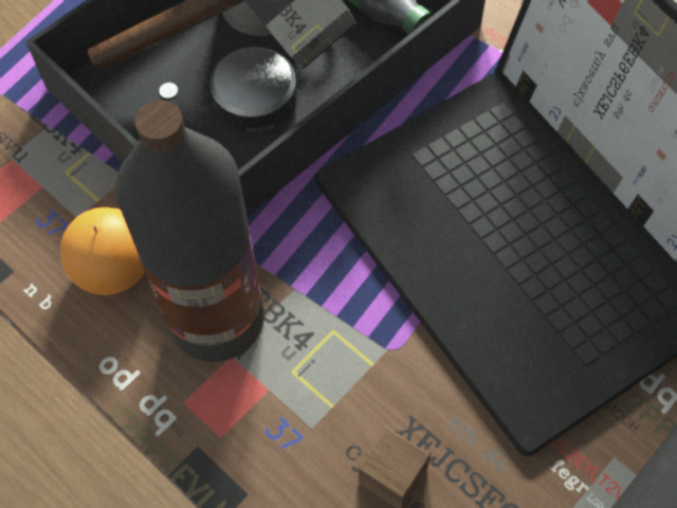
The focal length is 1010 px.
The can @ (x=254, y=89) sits 0.996 m from the camera.
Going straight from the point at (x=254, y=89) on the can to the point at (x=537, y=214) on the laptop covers 0.301 m.
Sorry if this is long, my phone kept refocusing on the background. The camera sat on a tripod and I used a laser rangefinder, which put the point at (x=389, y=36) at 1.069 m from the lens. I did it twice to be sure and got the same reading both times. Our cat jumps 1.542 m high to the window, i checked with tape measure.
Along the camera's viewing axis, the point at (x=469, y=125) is 1.003 m out.
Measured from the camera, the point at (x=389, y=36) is 1.069 m away.
